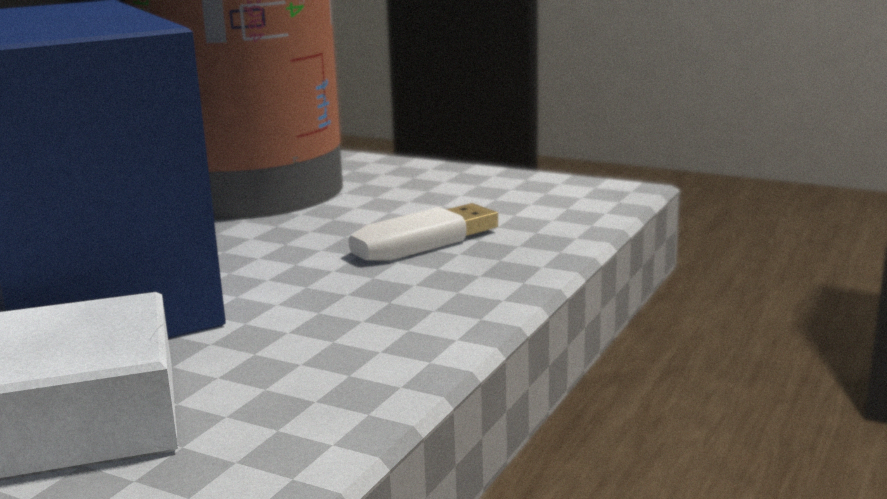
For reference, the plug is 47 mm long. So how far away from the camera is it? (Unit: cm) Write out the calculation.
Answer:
True span ≈ 4.7 cm (as stated)
Edge pixels: (349, 249), (497, 213)
Span in the image = √((497 - 349)² + (249 - 213)²) = 152 px
Focal length ≈ 1010 px
Distance = focal length × true span / span in the image = 1010 × 4.7 / 152 = 31.2 cm
